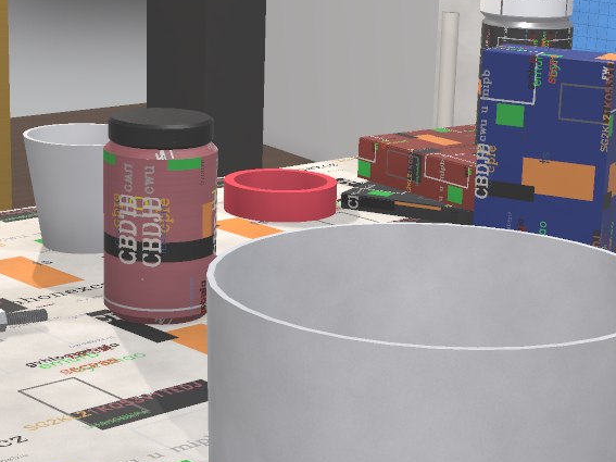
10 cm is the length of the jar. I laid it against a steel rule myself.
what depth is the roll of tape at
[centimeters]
About 94 centimeters.
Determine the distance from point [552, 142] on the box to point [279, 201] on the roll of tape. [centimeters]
About 21.6 centimeters.
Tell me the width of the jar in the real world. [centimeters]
About 5.2 centimeters.
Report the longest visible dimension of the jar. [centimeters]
10 centimeters.
